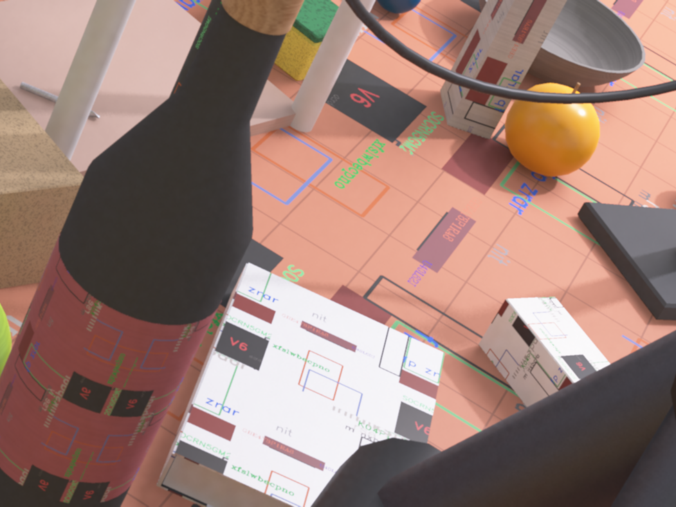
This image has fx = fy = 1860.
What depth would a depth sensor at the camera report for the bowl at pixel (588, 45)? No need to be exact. Around 156 cm.
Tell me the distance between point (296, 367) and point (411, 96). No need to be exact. Around 42 cm.
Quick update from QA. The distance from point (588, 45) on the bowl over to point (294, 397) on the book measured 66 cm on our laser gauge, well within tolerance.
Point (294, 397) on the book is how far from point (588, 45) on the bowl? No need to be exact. It's 66 cm.
